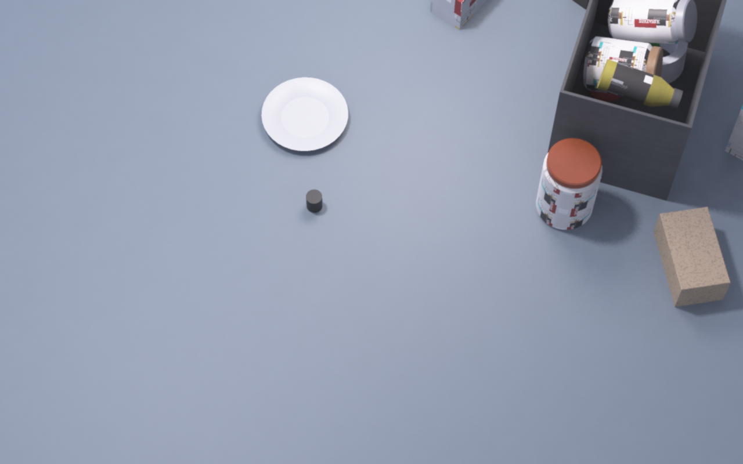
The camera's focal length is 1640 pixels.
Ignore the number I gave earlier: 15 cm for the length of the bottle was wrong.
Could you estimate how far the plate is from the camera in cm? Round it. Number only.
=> 266
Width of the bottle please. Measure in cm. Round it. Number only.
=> 5
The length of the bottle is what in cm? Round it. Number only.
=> 13
